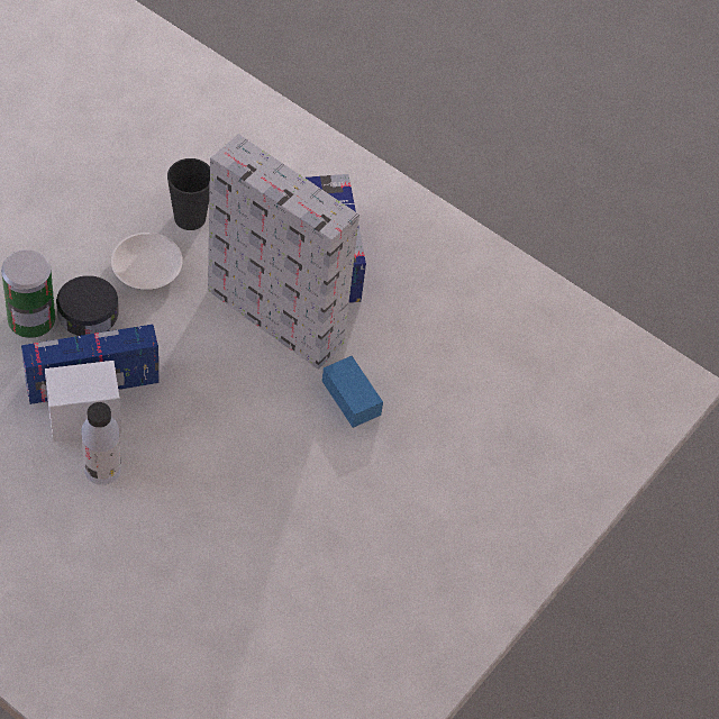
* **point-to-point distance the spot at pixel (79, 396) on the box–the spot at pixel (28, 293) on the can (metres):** 0.17
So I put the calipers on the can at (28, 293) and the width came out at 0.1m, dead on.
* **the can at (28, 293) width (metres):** 0.1
